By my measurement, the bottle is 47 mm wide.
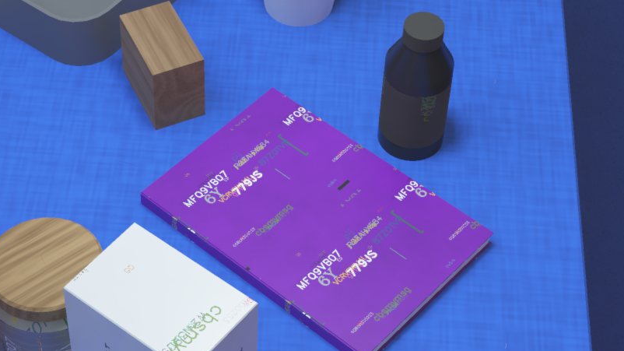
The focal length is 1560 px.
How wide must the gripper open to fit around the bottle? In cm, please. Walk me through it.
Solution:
True span = 4.7 cm (your figure)
So the width is 4.7 cm.
